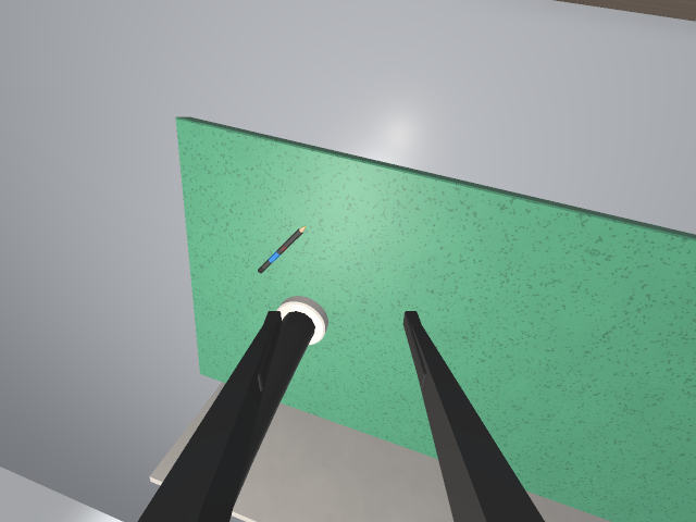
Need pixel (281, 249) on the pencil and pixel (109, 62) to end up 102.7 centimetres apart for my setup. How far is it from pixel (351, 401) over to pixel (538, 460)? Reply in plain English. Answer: They're about 34.4 centimetres apart.
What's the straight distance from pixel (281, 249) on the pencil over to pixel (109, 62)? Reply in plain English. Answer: 120.3 centimetres or so.
